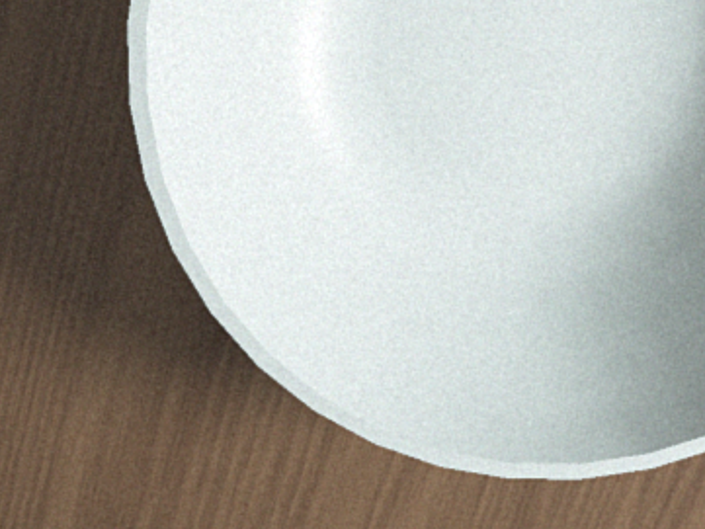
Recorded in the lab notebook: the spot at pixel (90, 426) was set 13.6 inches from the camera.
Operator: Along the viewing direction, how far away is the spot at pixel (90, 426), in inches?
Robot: Depth: 13.6 inches.
